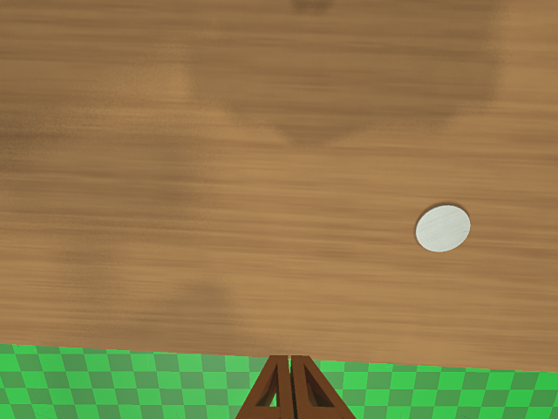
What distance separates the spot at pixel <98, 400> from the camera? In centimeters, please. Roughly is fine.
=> 26 cm.
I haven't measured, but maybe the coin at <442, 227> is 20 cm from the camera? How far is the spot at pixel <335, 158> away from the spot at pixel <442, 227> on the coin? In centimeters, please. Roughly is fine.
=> 6 cm.
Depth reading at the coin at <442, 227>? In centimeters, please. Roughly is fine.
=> 21 cm.
